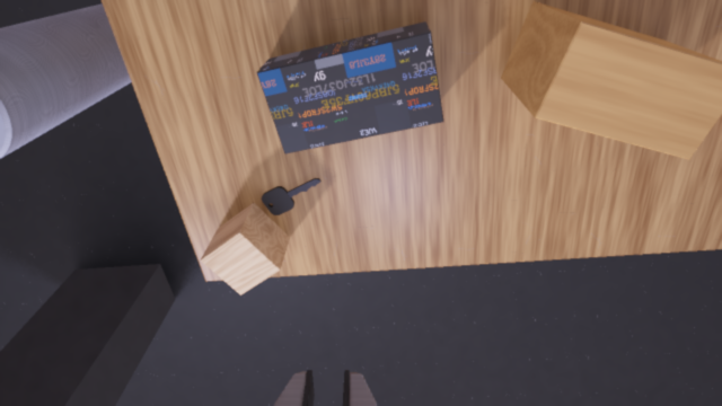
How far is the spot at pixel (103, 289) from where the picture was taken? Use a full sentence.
The distance between the lens and the spot at pixel (103, 289) is 148.9 cm.
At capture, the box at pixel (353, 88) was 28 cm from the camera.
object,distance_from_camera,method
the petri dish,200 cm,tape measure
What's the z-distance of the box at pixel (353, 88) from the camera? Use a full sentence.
The z-distance from the camera to the box at pixel (353, 88) is 28 cm.
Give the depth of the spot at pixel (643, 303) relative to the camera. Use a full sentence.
Relative to the camera, the spot at pixel (643, 303) sits at a depth of 153 cm.
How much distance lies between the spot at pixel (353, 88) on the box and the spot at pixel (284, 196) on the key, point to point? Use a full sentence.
A string stretched from the spot at pixel (353, 88) on the box to the spot at pixel (284, 196) on the key would measure 12.1 cm.
